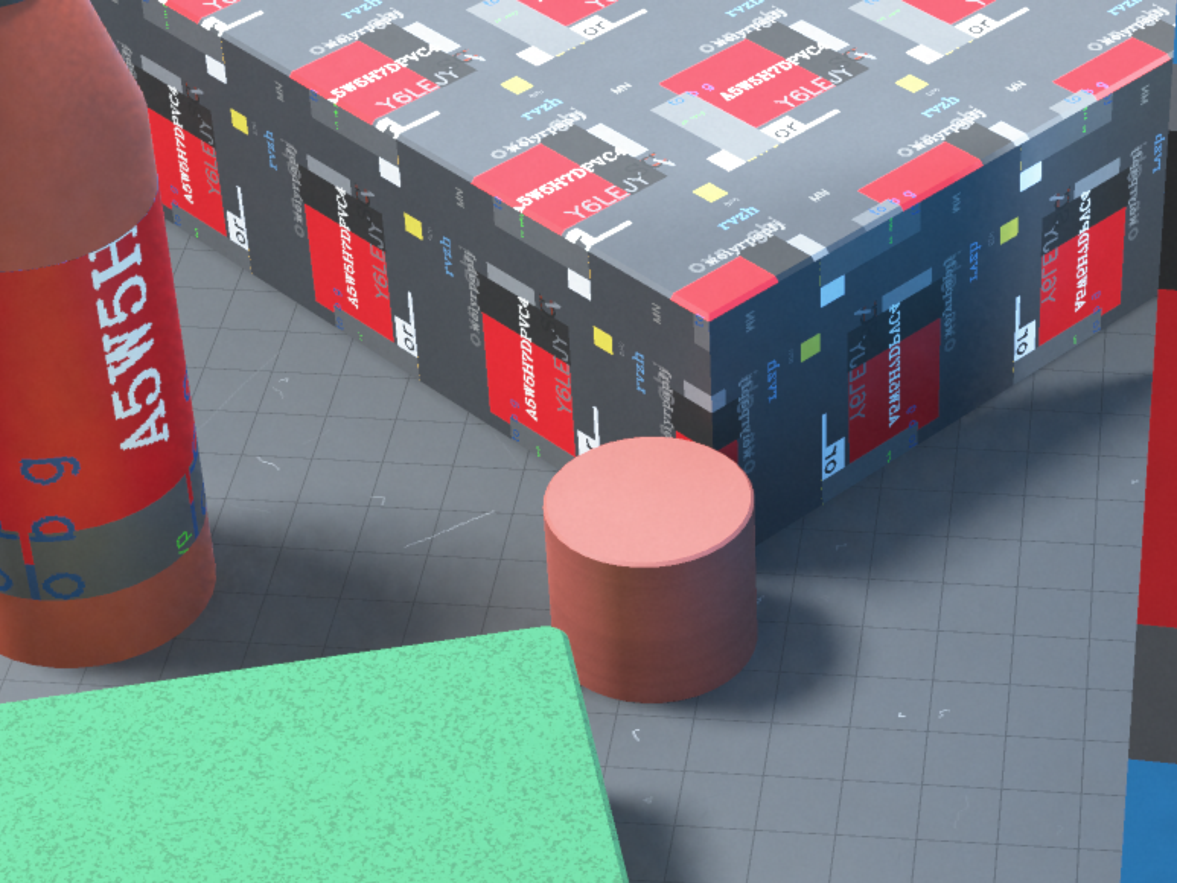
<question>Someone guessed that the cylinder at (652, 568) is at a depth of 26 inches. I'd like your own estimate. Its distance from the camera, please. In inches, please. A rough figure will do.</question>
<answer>22 inches</answer>
